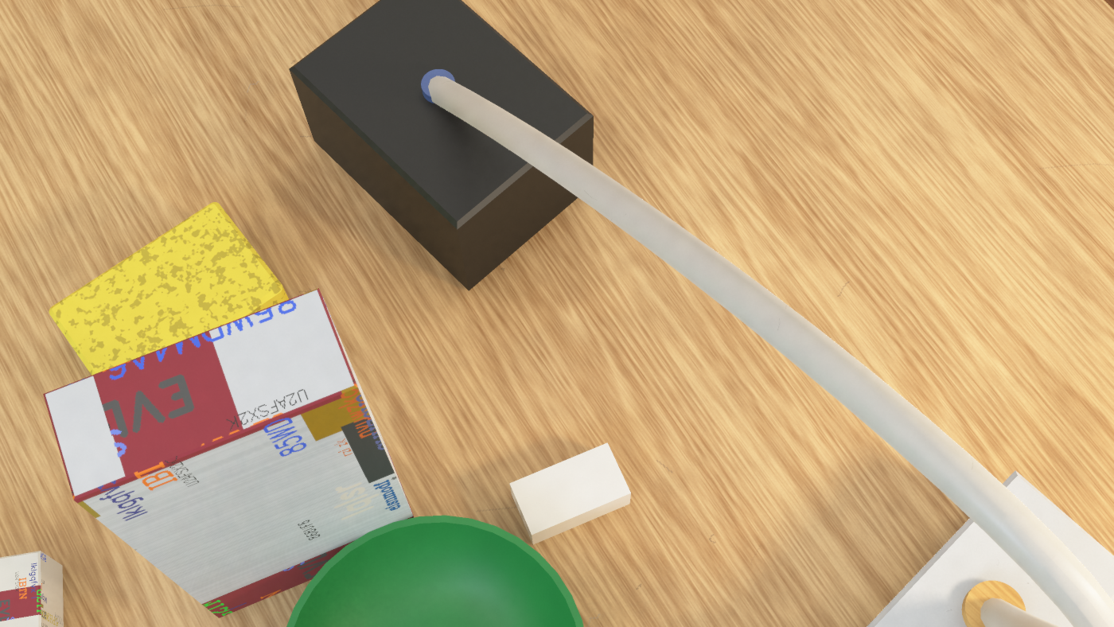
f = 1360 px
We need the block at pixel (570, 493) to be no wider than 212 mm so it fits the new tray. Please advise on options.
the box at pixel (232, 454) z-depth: 432 mm
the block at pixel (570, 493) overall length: 46 mm
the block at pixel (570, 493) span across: 27 mm
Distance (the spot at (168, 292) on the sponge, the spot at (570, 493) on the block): 201 mm
